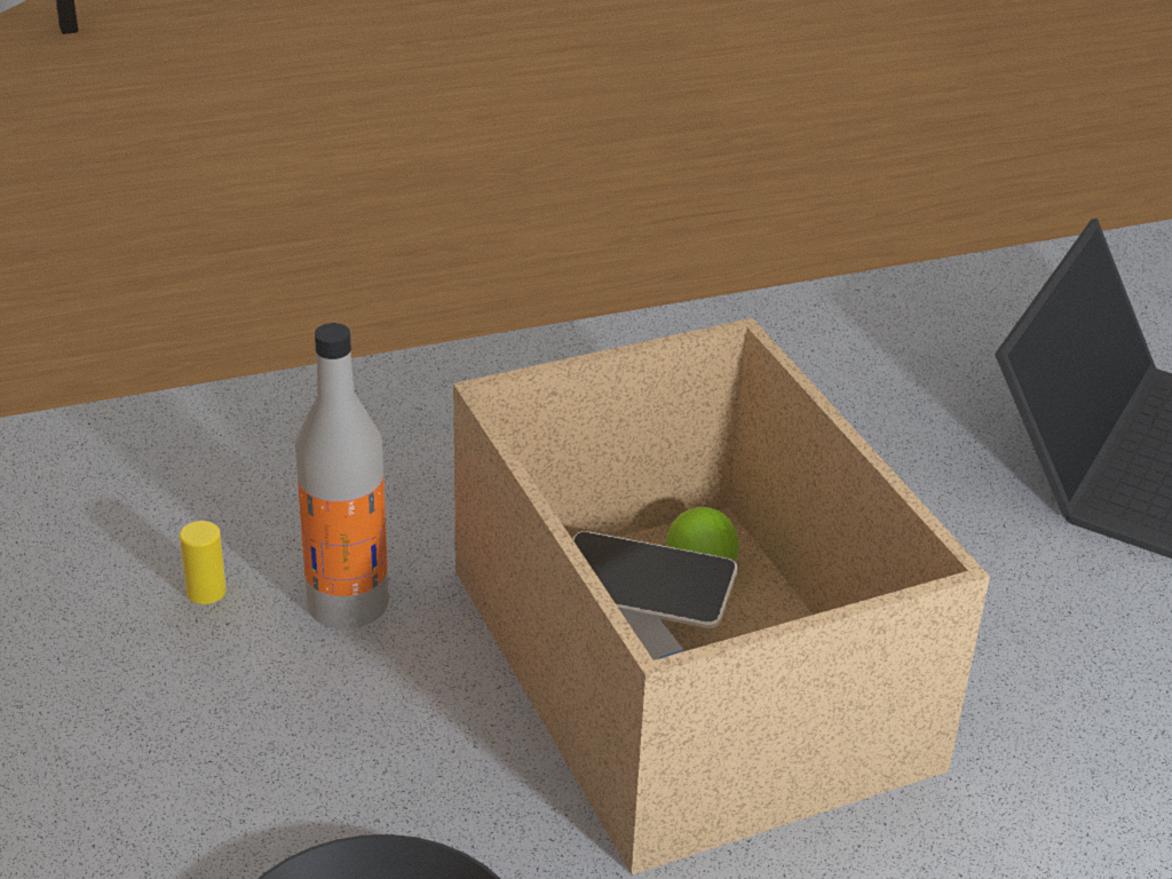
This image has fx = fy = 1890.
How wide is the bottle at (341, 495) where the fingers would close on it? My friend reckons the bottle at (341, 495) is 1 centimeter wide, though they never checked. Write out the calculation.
Depth ≈ 165.1 cm
Opposite edges: (298, 478), (383, 473)
Size in pixels = sqrt((383 - 298)^2 + (478 - 473)^2) = 85 px
True size = depth * size in pixels / focal length = 165.1 * 85 / 1890 = 7.4 cm
